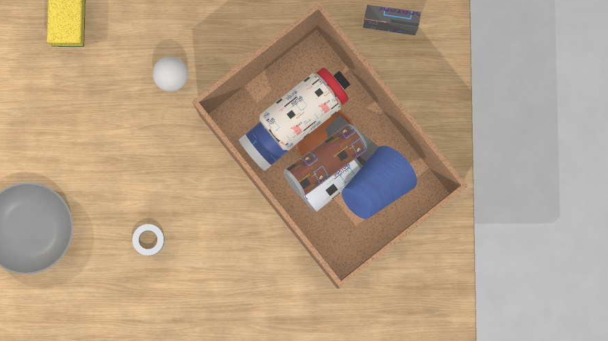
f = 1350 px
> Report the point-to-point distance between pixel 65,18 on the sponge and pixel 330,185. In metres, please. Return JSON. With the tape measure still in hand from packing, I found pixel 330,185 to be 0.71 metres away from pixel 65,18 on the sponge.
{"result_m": 0.71}
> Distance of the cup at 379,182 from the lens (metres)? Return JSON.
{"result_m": 2.83}
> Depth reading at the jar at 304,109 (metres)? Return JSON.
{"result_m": 2.83}
